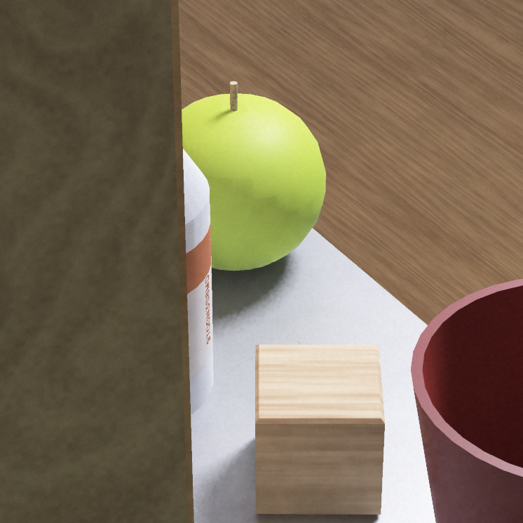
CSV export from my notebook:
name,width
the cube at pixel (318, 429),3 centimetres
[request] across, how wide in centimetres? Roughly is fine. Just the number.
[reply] 3
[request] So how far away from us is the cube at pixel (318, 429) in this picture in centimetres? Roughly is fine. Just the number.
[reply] 46
